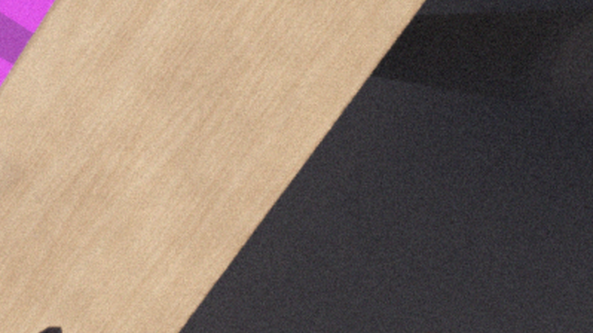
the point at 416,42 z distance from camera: 69.6 centimetres
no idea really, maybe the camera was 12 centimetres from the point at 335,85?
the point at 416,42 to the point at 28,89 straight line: 51.3 centimetres
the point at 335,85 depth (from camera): 33 centimetres
